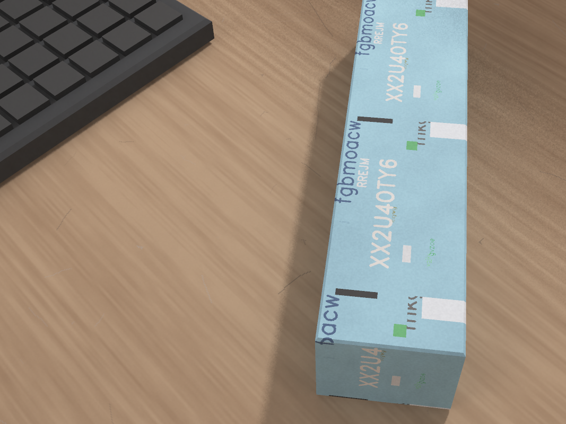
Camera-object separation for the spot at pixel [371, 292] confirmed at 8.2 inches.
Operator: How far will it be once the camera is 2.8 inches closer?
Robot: 5.4 inches
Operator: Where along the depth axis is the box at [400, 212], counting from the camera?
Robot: 8.8 inches
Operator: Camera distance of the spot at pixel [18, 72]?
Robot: 11.8 inches
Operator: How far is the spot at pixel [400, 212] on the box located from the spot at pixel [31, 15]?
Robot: 7.1 inches
